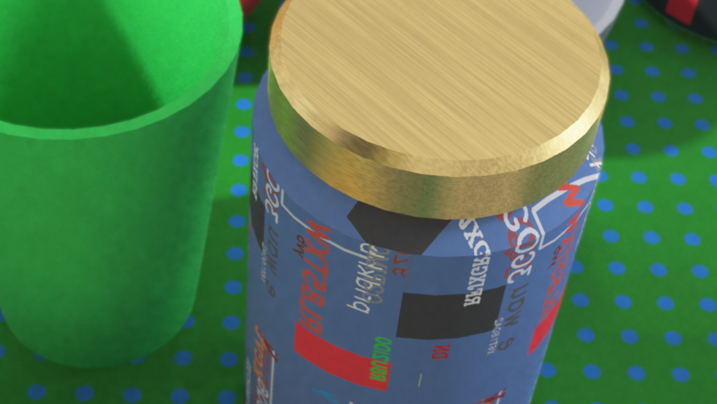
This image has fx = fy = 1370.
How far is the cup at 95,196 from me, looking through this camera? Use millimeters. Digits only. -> 296
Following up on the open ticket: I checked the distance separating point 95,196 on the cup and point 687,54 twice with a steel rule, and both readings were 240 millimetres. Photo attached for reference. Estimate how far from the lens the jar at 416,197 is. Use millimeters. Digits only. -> 237
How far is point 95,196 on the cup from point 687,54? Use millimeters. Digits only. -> 240
